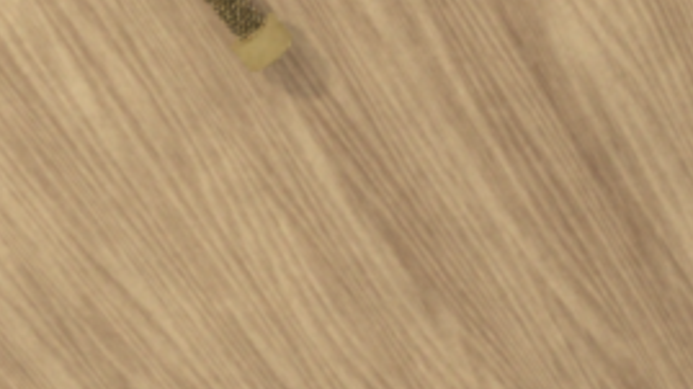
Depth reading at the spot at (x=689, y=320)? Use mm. 376
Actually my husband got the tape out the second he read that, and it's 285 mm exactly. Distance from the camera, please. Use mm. 285
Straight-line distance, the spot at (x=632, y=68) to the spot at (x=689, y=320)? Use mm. 67
